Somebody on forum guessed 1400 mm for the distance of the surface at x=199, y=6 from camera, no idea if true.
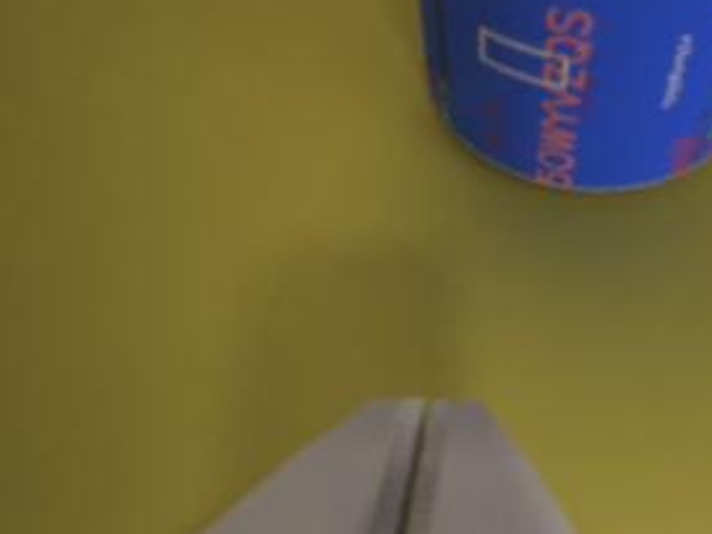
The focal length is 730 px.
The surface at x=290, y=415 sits 134 mm from the camera.
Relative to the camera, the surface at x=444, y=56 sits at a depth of 135 mm.
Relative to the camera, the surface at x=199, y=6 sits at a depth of 191 mm.
